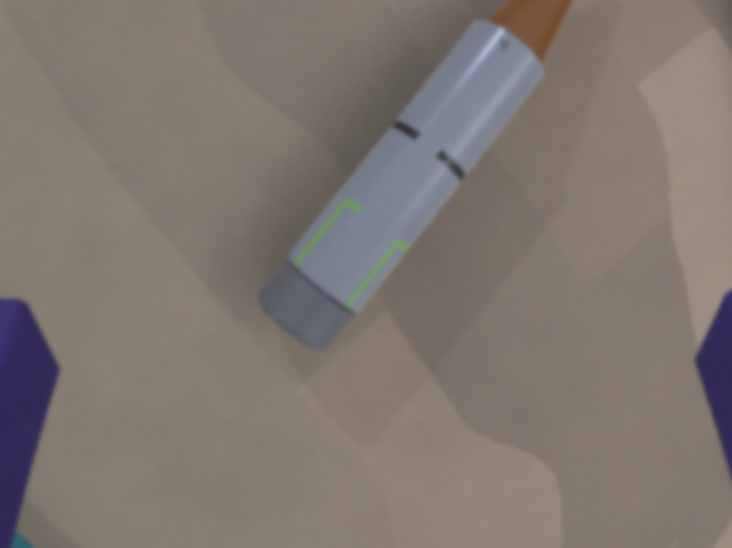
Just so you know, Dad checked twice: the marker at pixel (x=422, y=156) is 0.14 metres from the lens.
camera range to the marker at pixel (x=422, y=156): 0.14 metres
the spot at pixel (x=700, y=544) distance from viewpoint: 0.21 metres
